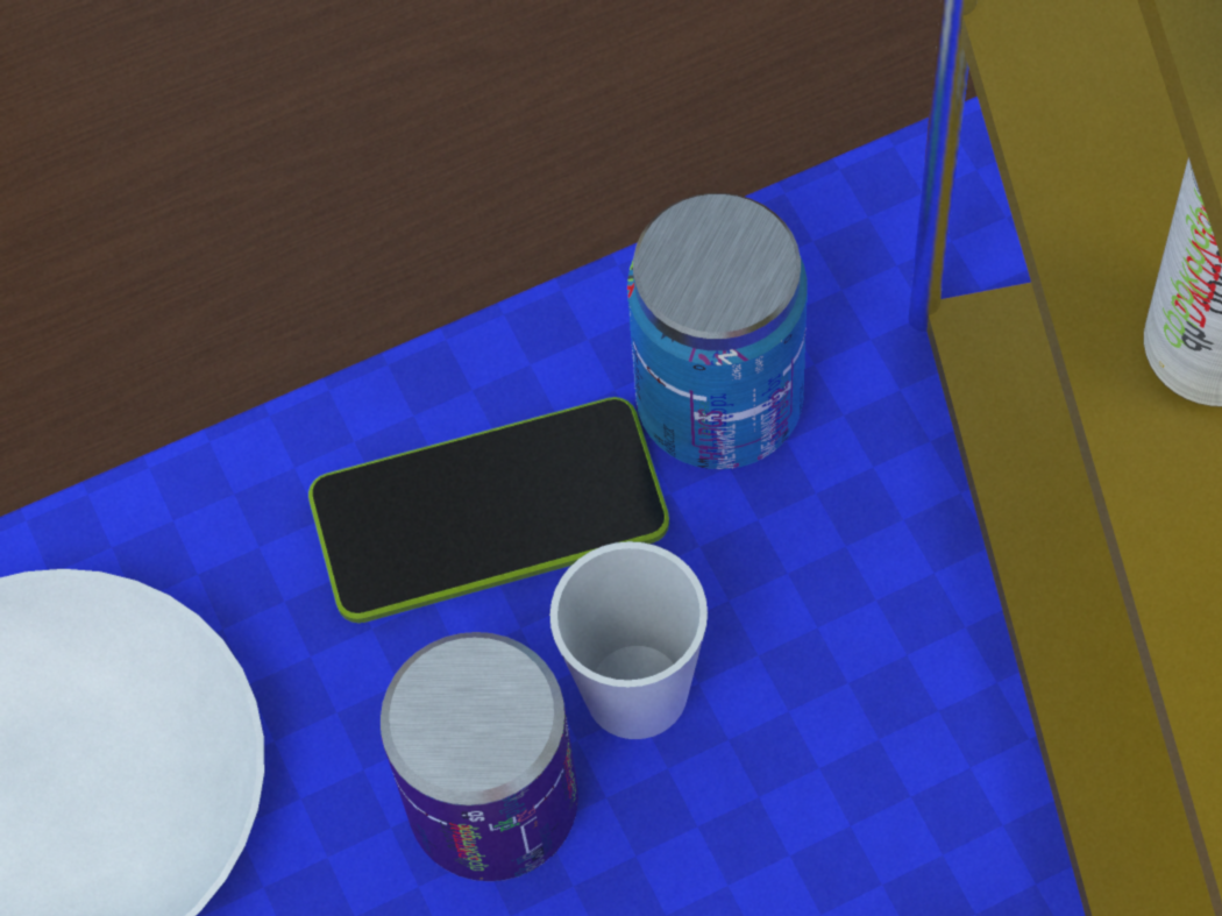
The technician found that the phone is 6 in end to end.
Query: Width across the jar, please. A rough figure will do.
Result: 3 in
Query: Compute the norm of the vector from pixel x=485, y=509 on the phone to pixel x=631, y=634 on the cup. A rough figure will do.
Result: 4 in
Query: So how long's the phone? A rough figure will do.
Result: 6 in
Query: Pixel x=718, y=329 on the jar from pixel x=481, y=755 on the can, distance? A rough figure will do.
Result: 8 in
